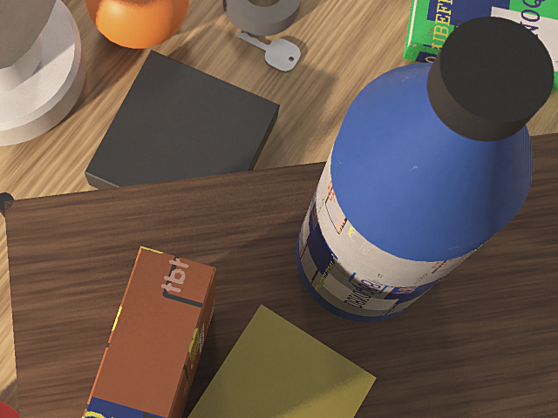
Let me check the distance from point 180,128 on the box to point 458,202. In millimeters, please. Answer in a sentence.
The distance from point 180,128 on the box to point 458,202 is 375 millimetres.
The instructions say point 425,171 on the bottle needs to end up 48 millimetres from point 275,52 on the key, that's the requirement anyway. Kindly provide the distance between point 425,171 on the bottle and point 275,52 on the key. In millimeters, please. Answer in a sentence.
A straight line from point 425,171 on the bottle to point 275,52 on the key would be 423 millimetres long.
